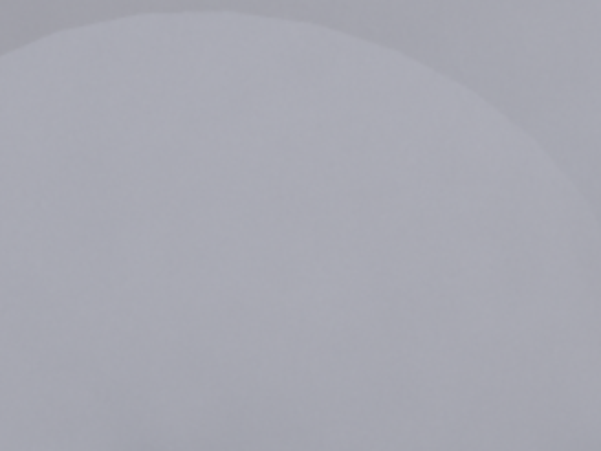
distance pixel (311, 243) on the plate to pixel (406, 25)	3.9 cm
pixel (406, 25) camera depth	12.7 cm
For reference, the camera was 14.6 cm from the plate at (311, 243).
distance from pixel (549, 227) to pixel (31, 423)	10.1 cm
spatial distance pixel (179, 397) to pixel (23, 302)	3.1 cm
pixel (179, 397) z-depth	16.3 cm
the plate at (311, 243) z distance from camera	14.6 cm
